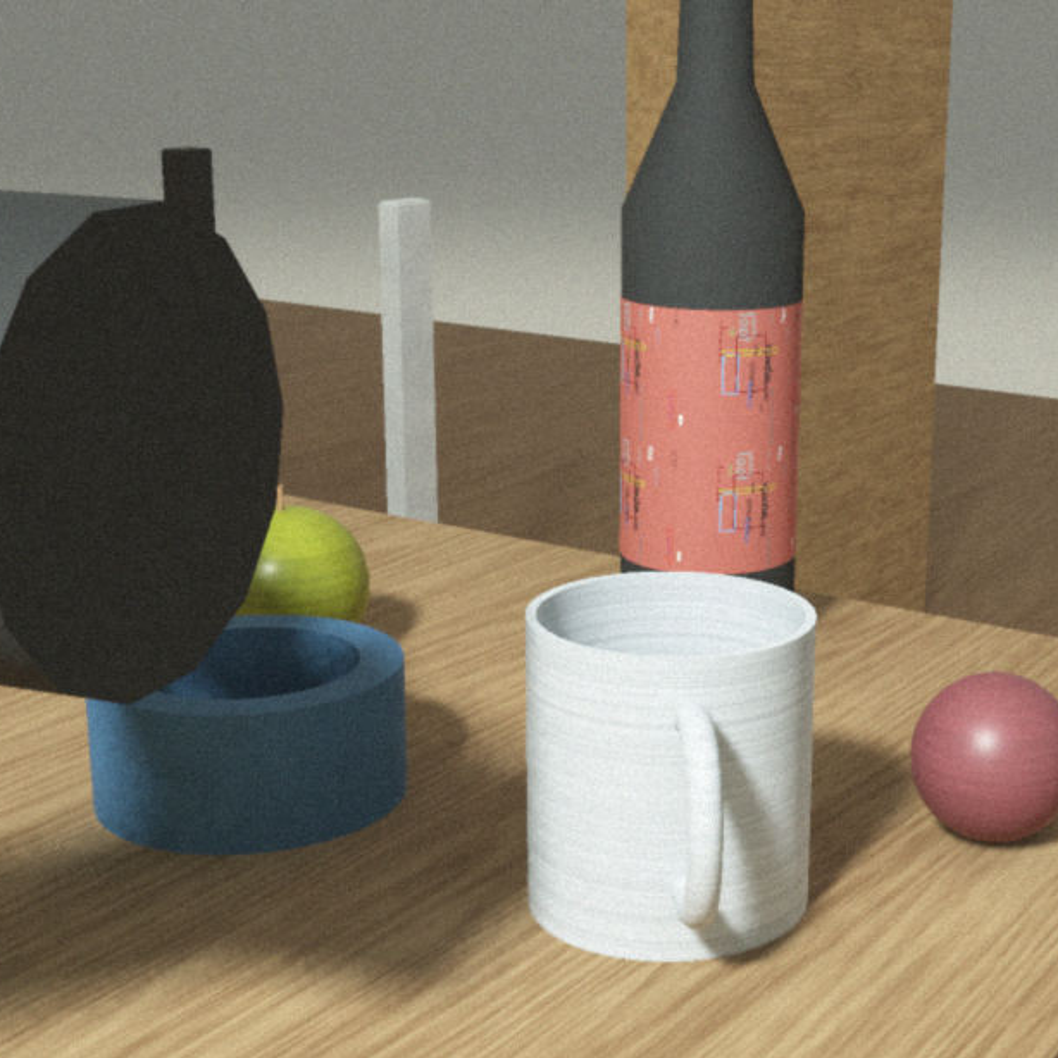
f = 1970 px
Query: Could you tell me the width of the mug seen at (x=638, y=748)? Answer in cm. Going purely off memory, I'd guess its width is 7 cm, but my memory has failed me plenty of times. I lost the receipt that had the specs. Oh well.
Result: About 8.4 centimeters
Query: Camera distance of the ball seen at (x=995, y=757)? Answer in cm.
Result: About 63.3 centimeters
